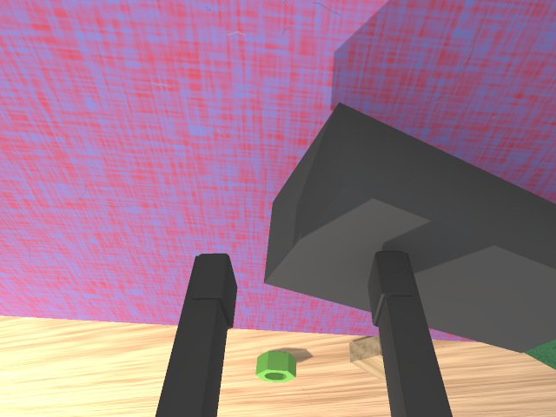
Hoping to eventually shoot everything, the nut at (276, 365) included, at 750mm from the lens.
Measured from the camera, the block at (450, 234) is 110mm away.
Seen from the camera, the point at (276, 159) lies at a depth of 145mm.
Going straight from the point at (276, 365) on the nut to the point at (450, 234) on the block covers 205mm.
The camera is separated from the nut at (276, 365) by 279mm.
